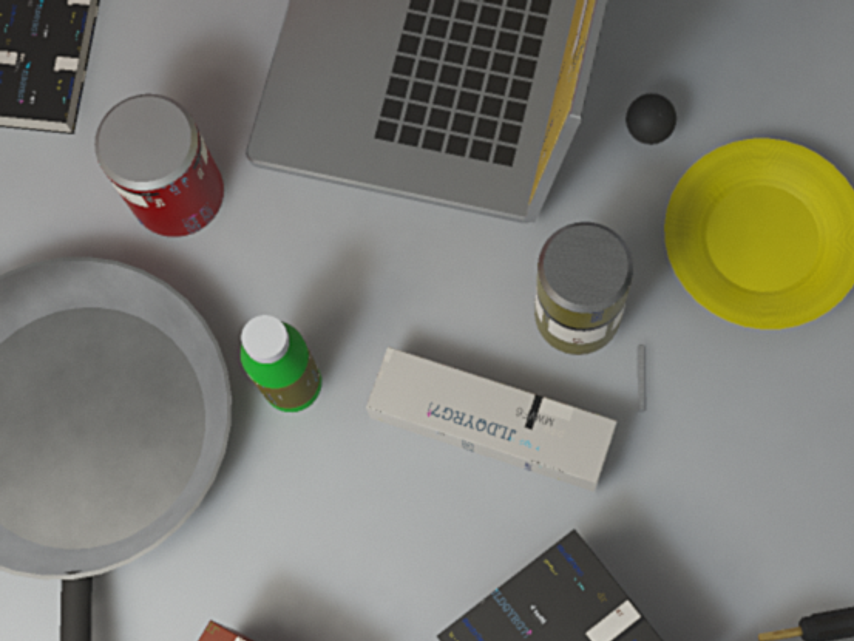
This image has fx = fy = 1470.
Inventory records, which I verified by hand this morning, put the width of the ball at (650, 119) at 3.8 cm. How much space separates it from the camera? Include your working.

Real size: about 3.8 cm (given)
Endpoints: (626, 118), (675, 118)
Size in the image = 675 - 626 = 49 px
Distance = focal length * real size / size in the image = 1470 * 3.8 / 49 = 114.0 cm
